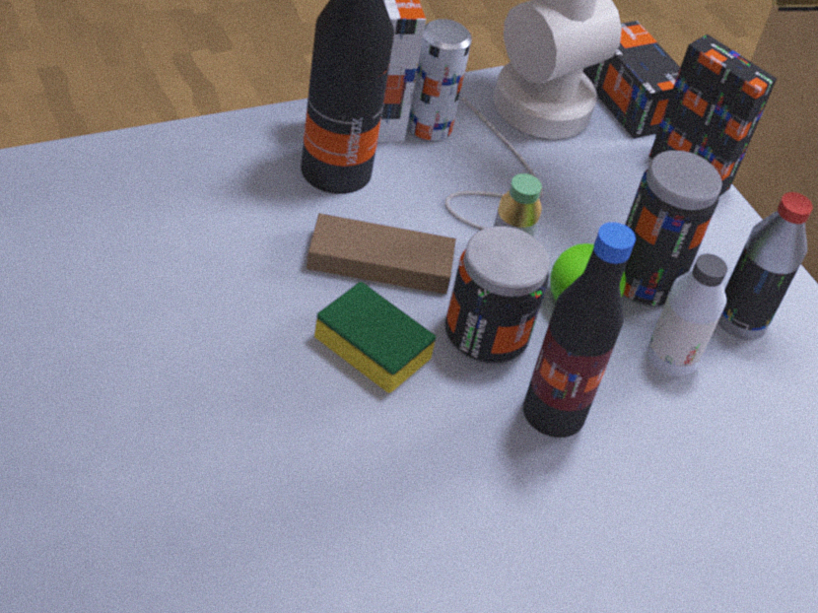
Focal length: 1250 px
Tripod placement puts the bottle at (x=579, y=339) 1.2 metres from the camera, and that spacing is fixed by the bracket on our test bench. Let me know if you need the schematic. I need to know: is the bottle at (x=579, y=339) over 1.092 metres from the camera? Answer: yes
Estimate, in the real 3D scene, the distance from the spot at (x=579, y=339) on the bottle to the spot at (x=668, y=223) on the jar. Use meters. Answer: 0.232 metres
